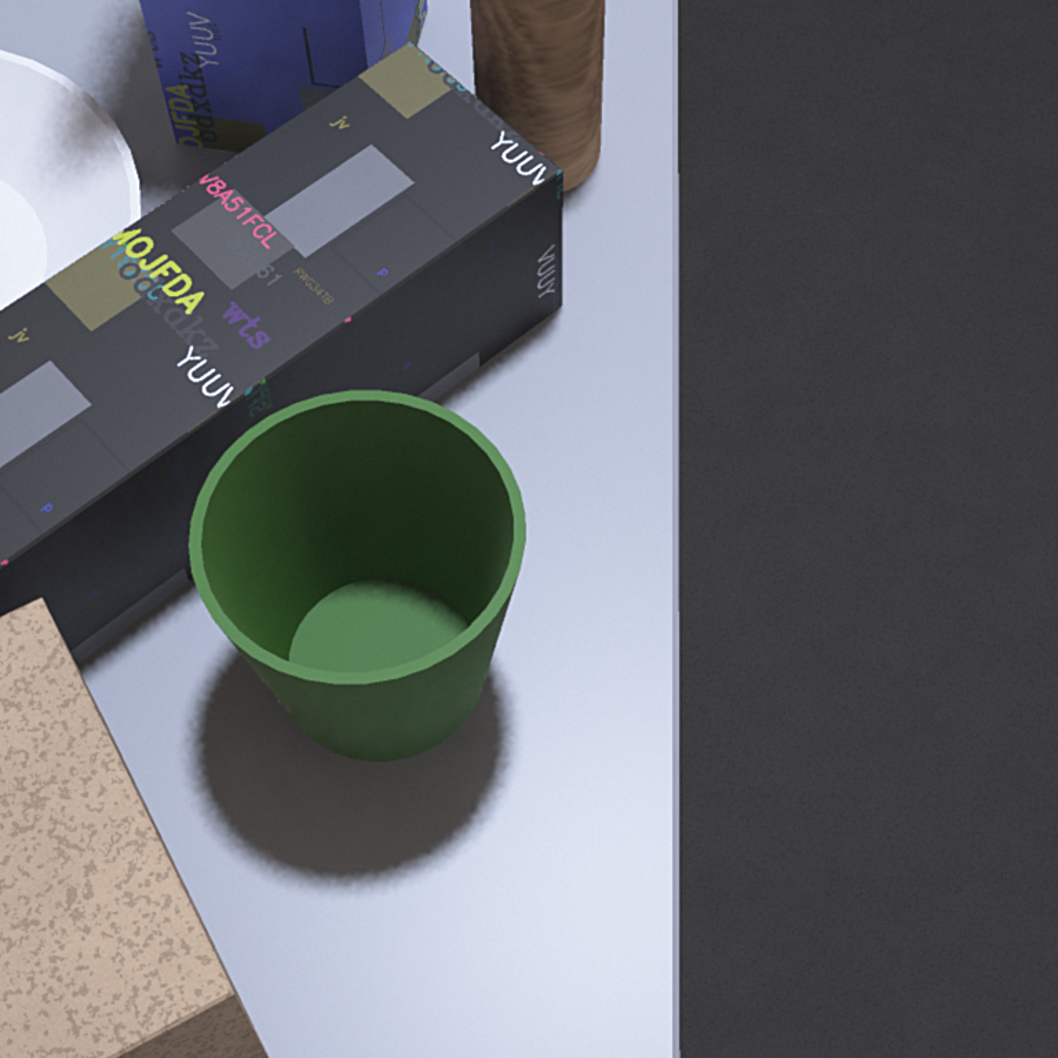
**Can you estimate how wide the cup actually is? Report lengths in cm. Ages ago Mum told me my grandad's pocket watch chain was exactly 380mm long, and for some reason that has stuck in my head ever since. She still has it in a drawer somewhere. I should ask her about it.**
8.1 centimetres

